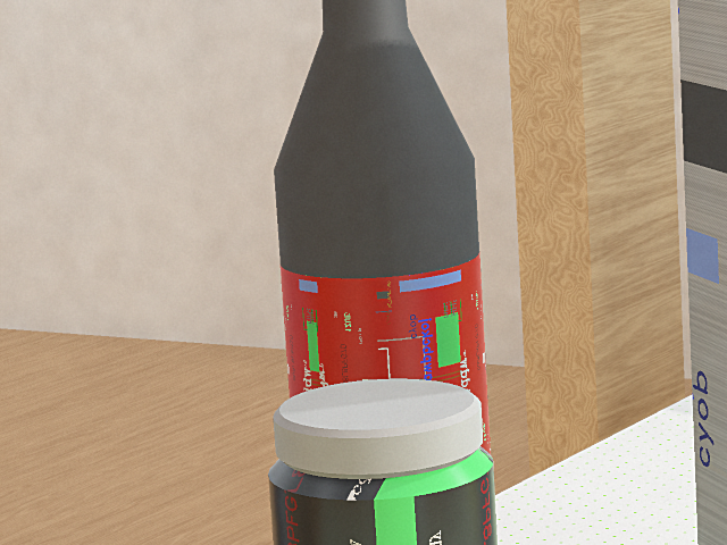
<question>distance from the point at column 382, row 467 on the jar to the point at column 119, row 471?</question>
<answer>Approximately 3.228 meters.</answer>
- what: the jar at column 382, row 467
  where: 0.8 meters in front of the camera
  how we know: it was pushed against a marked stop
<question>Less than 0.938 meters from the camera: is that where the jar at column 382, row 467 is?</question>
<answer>yes</answer>
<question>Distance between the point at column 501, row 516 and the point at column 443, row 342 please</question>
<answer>It comes to 0.229 meters.</answer>
